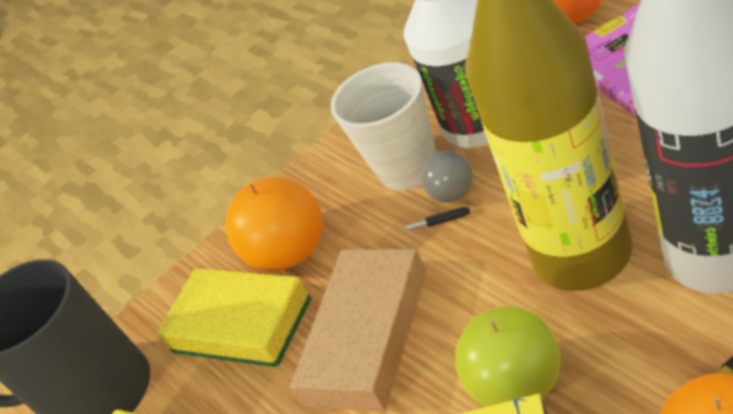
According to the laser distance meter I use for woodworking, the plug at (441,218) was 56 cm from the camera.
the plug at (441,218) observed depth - 56 cm.
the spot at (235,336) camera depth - 53.1 cm.
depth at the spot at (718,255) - 44.2 cm.
